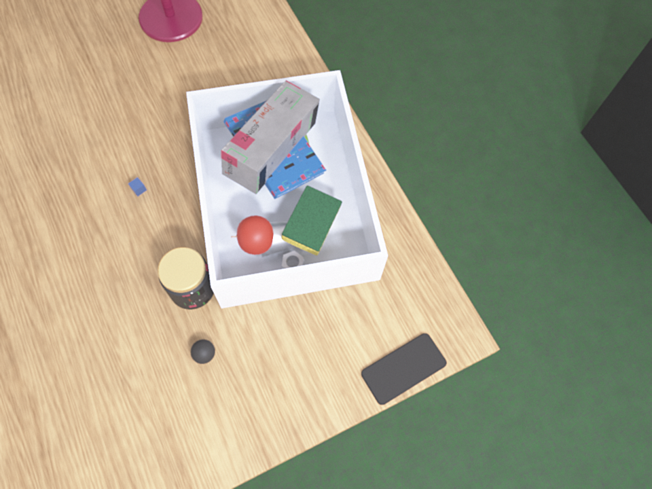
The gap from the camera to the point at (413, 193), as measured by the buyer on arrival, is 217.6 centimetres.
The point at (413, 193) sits 217.6 centimetres from the camera.
